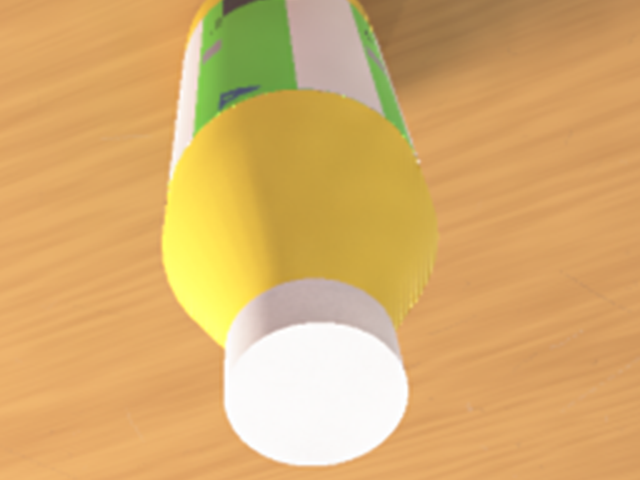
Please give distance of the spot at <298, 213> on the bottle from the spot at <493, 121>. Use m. Roughly 0.151 metres.
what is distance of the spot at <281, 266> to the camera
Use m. Roughly 0.171 metres.
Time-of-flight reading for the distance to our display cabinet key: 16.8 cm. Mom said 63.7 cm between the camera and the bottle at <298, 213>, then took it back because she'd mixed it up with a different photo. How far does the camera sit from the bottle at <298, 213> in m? Roughly 0.177 metres.
